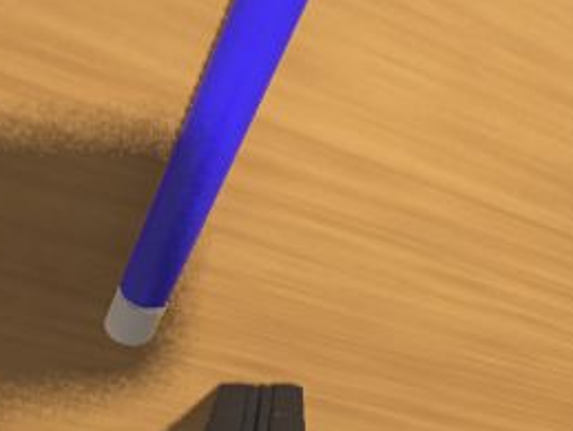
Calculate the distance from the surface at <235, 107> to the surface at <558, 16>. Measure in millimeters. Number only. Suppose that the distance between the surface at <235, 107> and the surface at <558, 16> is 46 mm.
46

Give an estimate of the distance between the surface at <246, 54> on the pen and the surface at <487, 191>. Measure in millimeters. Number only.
45

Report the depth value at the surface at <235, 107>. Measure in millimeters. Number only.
74

